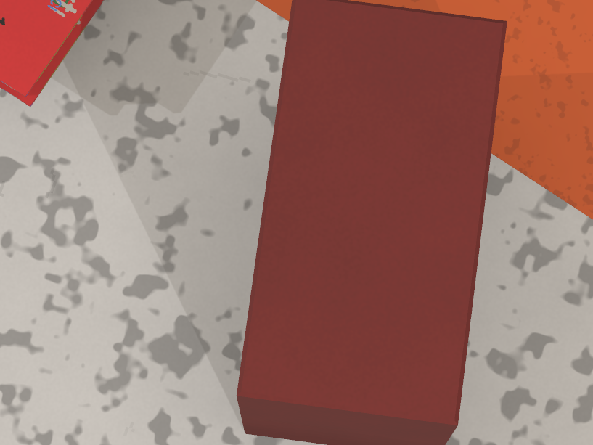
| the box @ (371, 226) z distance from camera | 45 cm |
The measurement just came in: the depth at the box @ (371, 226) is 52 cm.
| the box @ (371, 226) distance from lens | 52 cm |
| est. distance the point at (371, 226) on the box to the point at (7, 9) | 13 cm |
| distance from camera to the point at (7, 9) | 59 cm |
